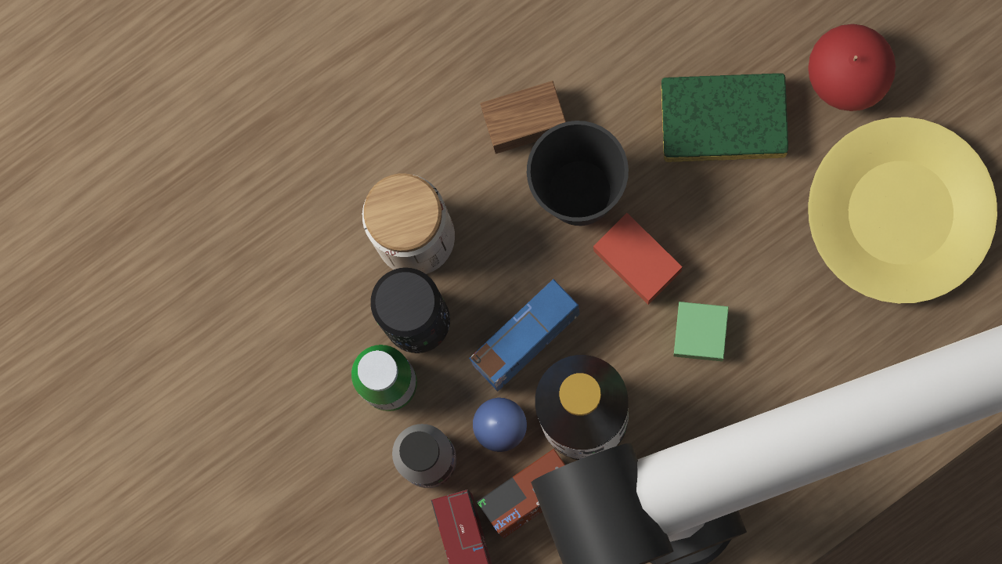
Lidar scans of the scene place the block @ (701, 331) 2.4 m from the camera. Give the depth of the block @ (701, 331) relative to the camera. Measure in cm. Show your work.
Depth ≈ 240.0 cm (as stated)
There's nothing to calculate: the depth is 240.0 cm.
